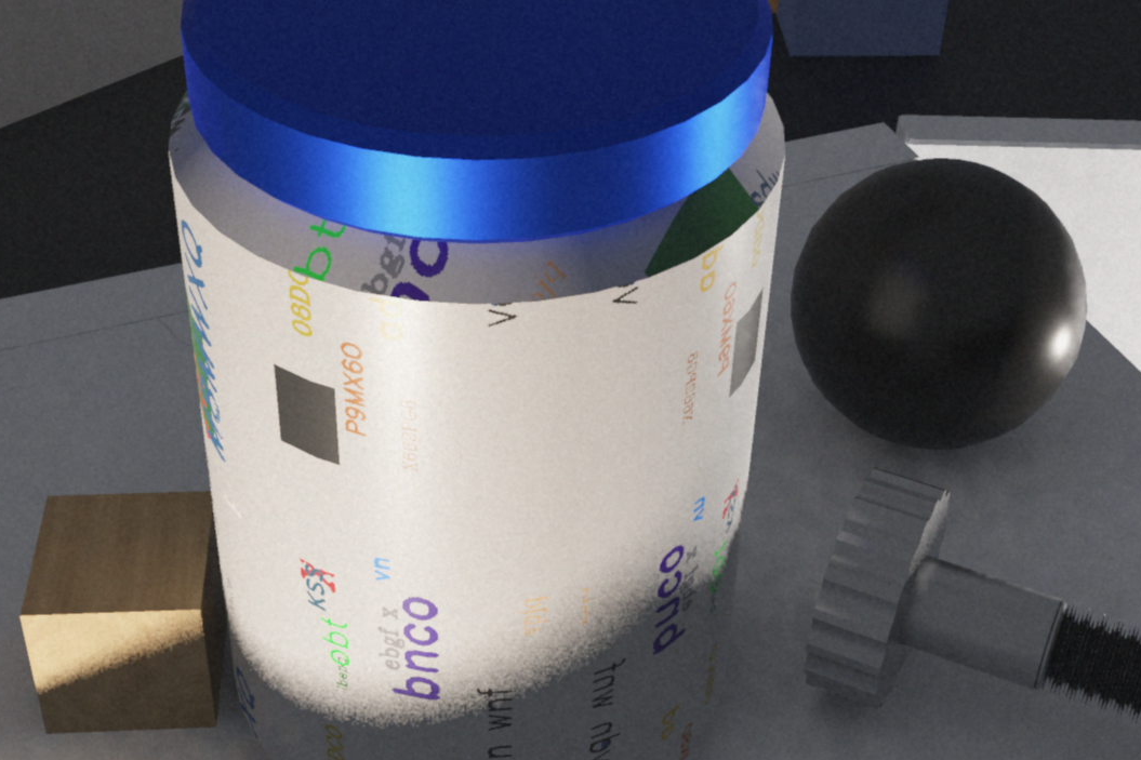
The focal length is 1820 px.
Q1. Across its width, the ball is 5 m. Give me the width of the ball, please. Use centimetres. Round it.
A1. It looks closer to 5 cm, so I'd double-check that 5 m.

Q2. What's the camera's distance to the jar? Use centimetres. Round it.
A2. Close to 22 cm.

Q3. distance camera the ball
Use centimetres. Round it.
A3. 33 cm from the camera.

